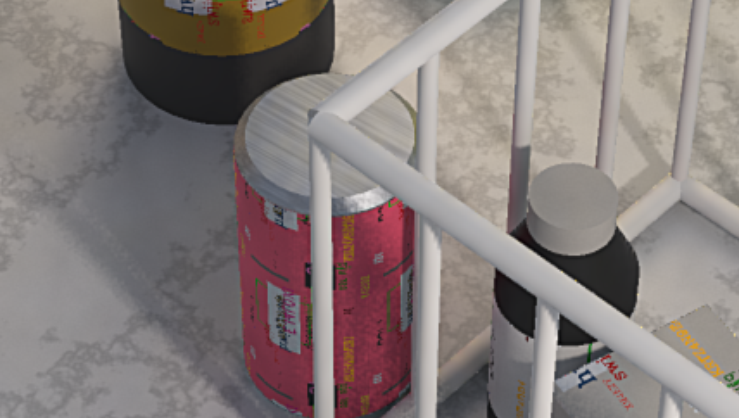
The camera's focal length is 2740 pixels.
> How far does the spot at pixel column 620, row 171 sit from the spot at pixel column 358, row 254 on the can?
0.188 m.
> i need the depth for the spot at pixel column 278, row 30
1.072 m.
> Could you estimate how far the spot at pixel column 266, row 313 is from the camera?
0.969 m.
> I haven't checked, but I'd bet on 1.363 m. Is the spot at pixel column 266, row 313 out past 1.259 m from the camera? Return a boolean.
False
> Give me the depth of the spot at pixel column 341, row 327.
0.961 m.
